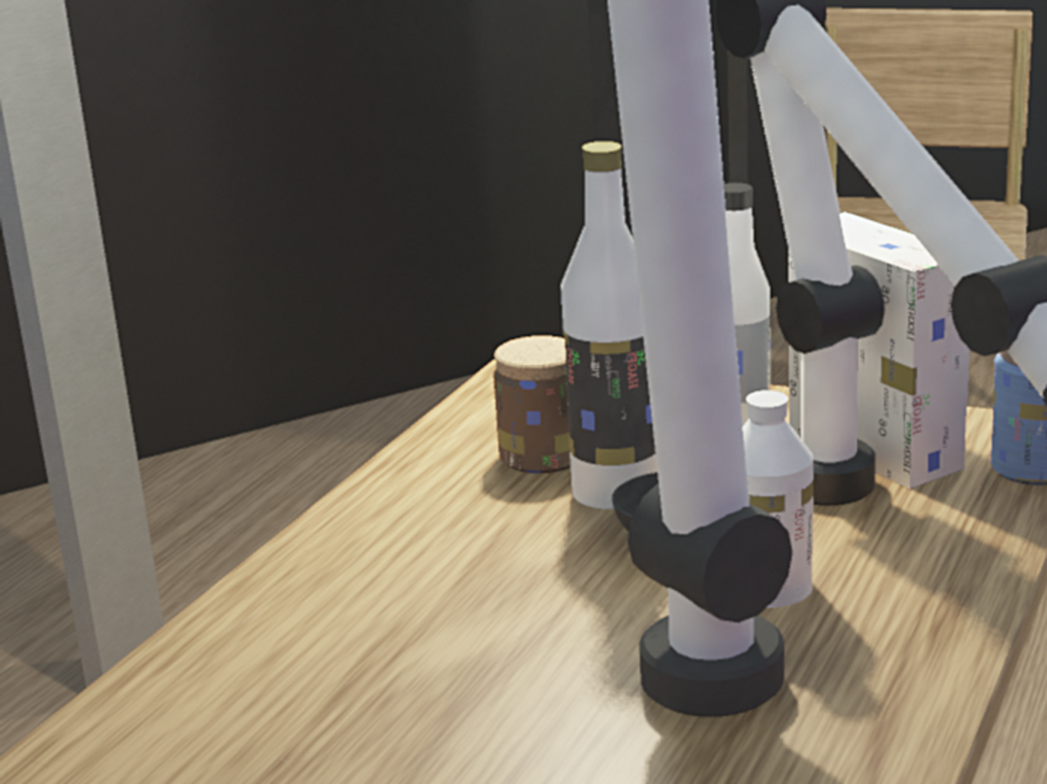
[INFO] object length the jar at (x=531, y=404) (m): 0.12
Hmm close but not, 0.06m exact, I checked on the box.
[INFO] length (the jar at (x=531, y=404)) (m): 0.06
